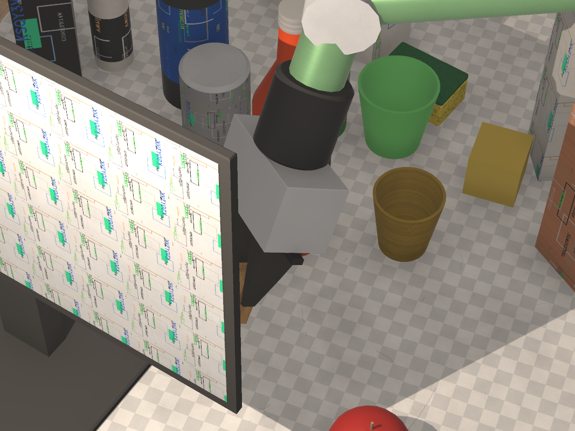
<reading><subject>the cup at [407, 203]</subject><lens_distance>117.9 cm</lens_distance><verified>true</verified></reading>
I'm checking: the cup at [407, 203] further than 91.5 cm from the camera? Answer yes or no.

Yes

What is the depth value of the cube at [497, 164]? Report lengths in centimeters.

118.2 cm

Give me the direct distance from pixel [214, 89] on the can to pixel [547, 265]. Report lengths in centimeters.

34.2 cm

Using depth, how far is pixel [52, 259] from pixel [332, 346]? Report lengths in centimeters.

28.5 cm

